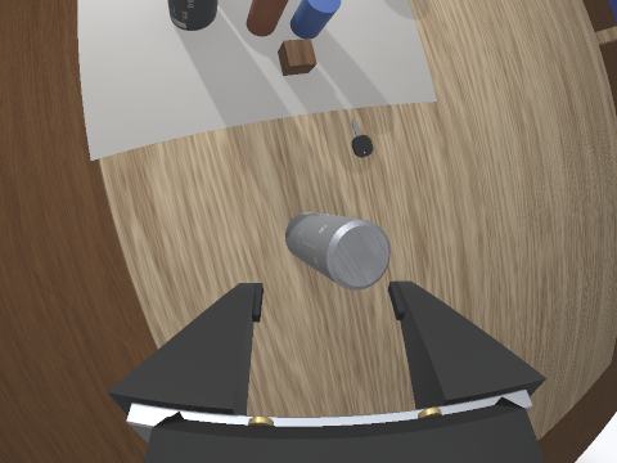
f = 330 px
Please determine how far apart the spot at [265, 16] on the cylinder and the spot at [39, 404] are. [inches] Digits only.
63.6
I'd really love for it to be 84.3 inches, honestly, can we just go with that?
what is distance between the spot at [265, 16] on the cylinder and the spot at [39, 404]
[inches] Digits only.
63.6
